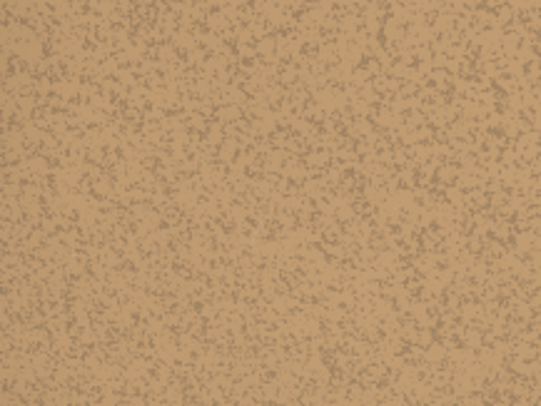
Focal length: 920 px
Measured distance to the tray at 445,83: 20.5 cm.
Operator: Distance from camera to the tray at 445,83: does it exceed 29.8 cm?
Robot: No.
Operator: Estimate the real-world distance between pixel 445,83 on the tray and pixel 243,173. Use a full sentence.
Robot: Measured in 3D, the distance from pixel 445,83 on the tray to pixel 243,173 is 5.5 cm.
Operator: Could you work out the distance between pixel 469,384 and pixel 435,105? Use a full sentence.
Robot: The distance from pixel 469,384 to pixel 435,105 is 7.5 cm.
